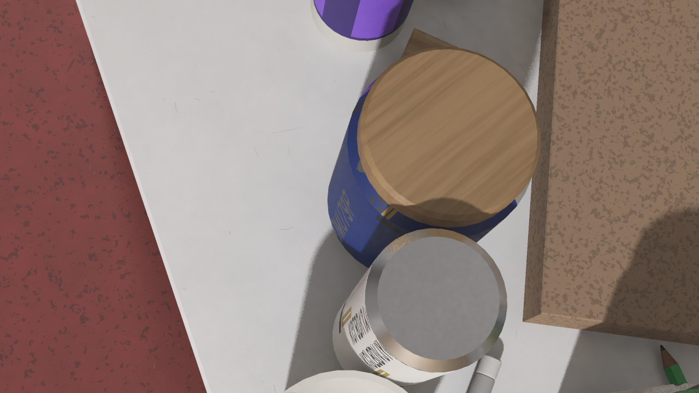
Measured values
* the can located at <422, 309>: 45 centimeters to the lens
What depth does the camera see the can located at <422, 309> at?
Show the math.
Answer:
Depth = 45.0 cm (your figure)
No estimate is needed, so the answer is 45.0 cm.
